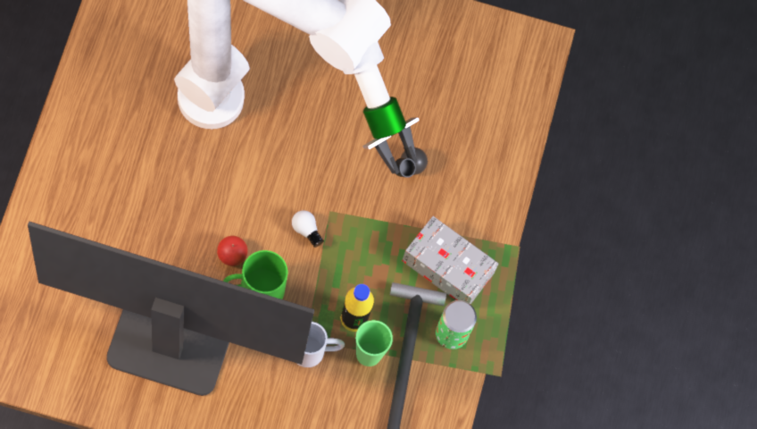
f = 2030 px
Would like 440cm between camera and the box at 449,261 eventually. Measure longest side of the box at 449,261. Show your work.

Depth ≈ 403.2 cm
Edge pixels: (416, 237), (483, 286)
Size in the image = sqrt((483 - 416)^2 + (286 - 237)^2) = 83 px
Real size = depth * size in the image / focal length = 403.2 * 83 / 2030 = 16.5 cm
